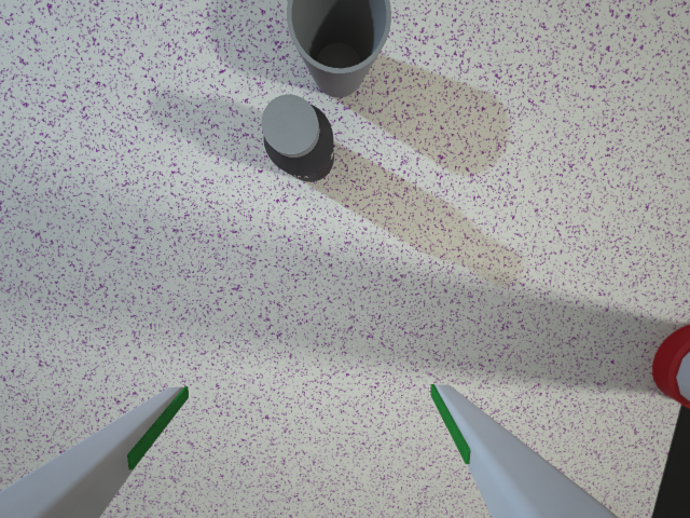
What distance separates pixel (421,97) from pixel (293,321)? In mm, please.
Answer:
Roughly 242 millimetres
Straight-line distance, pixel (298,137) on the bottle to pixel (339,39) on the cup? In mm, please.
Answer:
Roughly 156 millimetres
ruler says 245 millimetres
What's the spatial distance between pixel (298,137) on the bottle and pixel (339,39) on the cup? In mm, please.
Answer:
245 millimetres
